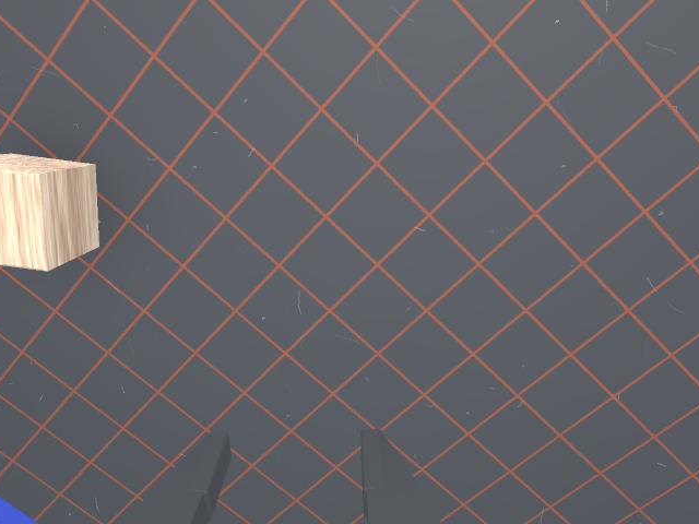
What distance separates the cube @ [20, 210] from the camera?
Around 17.3 cm.
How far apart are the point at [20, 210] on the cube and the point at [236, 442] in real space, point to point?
They're about 15.3 cm apart.
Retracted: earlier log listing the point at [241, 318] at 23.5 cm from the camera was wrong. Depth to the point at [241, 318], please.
22.5 cm from the camera.
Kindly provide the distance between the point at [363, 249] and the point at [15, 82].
Straight line: 16.7 cm.
